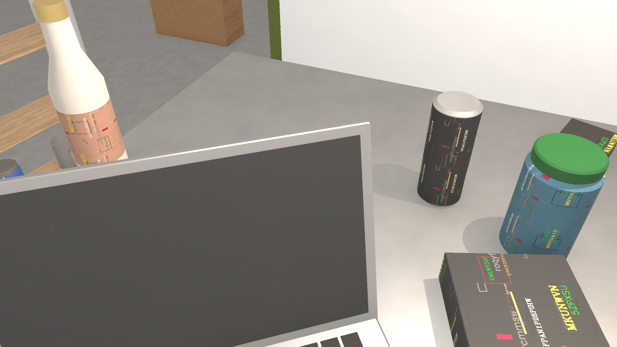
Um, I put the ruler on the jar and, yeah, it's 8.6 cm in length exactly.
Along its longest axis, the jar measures 8.6 cm.
